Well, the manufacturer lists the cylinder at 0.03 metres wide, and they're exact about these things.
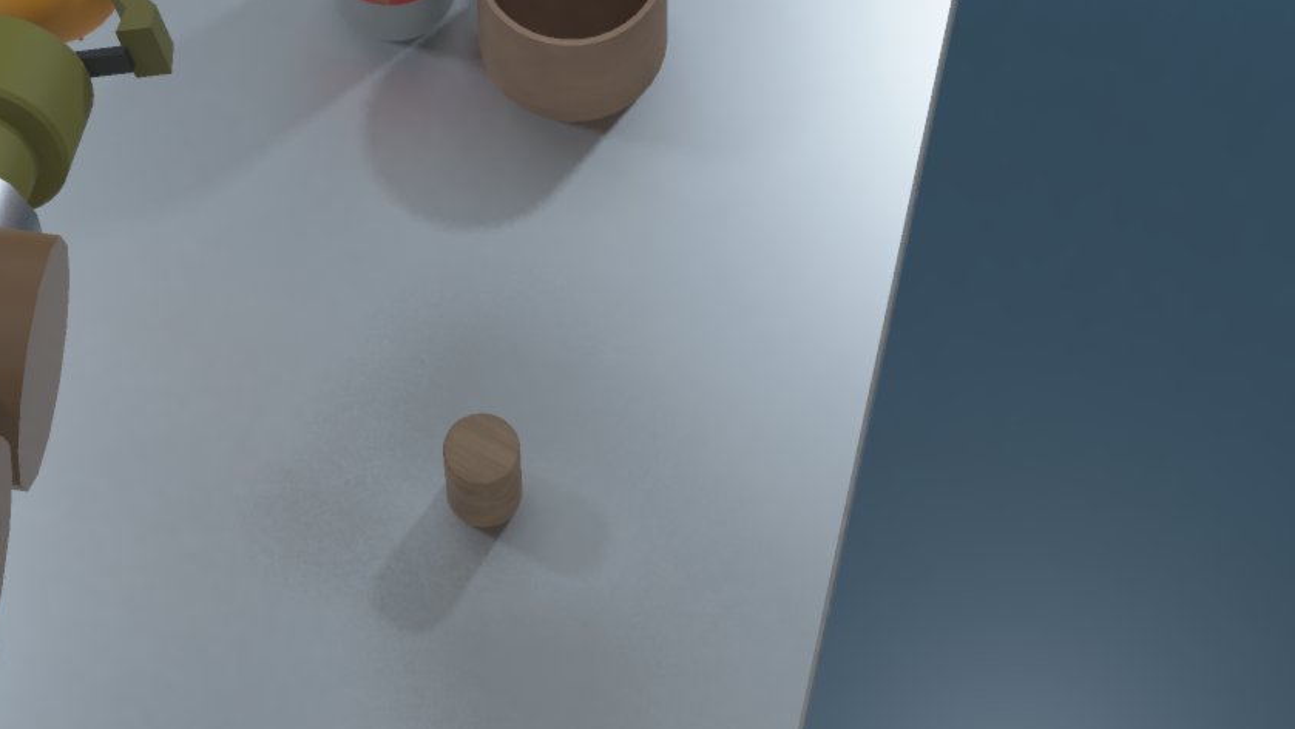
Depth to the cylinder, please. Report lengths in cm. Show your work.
Physical size = 3.0 cm (given)
Opposite edges: (445, 470), (520, 470)
Size in the image = 520 − 445 = 75 px
Focal length ≈ 6850 px
Distance = focal length × physical size ÷ size in the image = 6850 × 3.0 ÷ 75 = 274.0 cm
